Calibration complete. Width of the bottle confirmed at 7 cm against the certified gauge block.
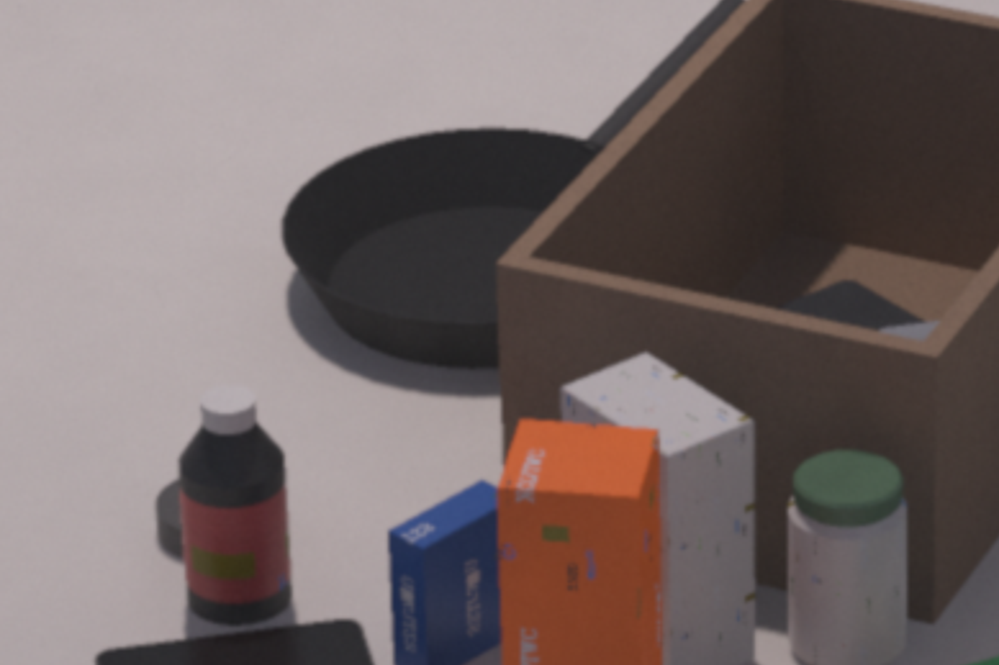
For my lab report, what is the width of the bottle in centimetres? 7 cm.
